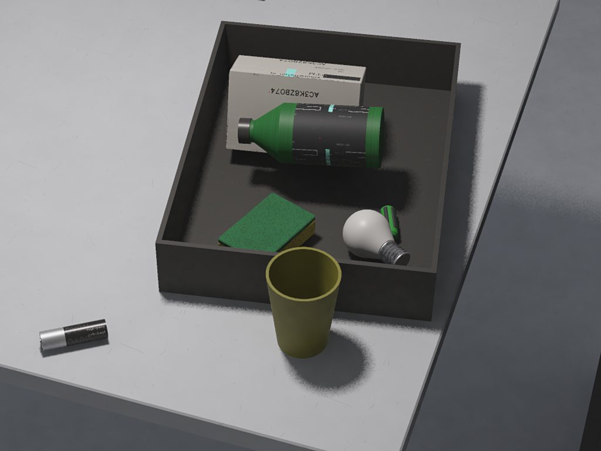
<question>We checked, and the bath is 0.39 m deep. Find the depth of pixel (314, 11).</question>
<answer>About 2.06 m</answer>
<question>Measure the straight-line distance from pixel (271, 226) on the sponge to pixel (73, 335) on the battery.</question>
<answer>About 0.25 m</answer>
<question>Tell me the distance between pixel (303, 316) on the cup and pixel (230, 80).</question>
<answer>About 0.35 m</answer>
